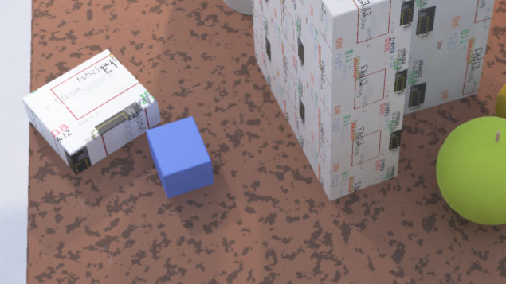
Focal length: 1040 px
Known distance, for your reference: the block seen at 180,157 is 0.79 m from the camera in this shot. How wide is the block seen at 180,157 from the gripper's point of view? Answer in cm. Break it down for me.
Distance = 79.0 cm (given)
Edges: (155, 164), (204, 148)
Apparent size = √((204 - 155)² + (164 - 148)²) = 52 px
Physical size = distance · apparent size / focal length = 79.0 · 52 / 1040 = 4.0 cm
